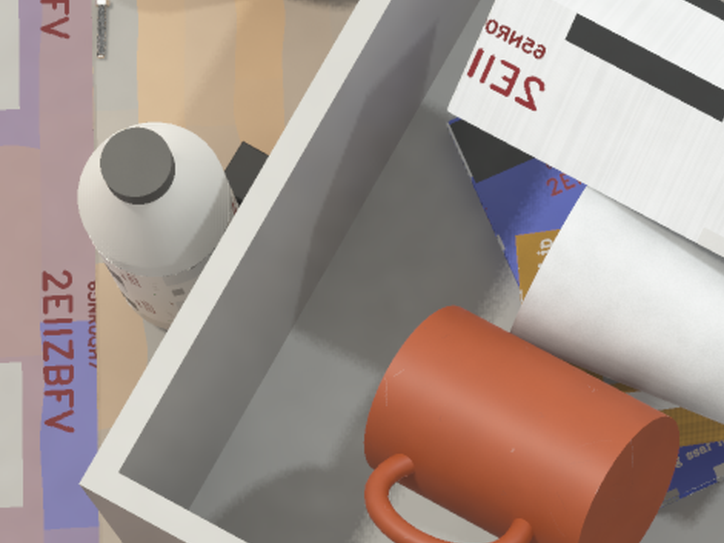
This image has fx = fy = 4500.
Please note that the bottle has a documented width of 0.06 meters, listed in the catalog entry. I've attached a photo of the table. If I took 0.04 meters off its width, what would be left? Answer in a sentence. That comes to 0.02 meters.
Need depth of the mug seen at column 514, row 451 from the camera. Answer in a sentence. The z-distance from the camera to the mug seen at column 514, row 451 is 1.7 meters.
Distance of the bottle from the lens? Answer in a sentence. The z-distance from the camera to the bottle is 1.77 meters.
